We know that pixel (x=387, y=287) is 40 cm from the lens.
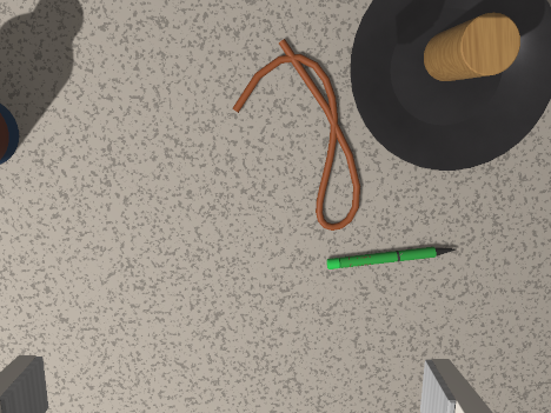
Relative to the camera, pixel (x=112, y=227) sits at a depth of 38 cm.
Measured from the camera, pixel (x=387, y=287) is 40 cm away.
